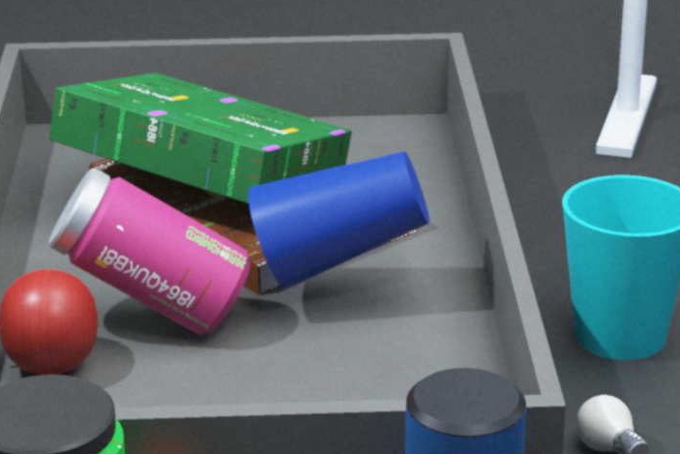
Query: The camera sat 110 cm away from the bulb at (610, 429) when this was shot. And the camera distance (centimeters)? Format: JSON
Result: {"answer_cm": 110}
